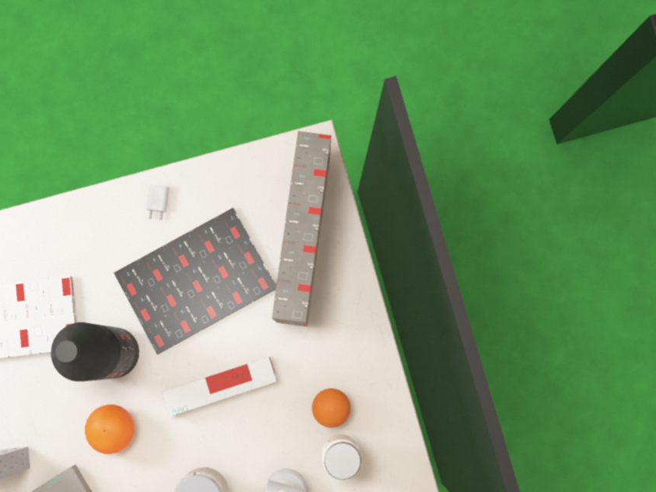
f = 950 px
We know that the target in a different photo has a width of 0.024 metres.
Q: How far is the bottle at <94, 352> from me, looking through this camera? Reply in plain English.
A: Approximately 1.37 metres.
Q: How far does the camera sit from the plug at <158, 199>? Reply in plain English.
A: 1.64 metres.
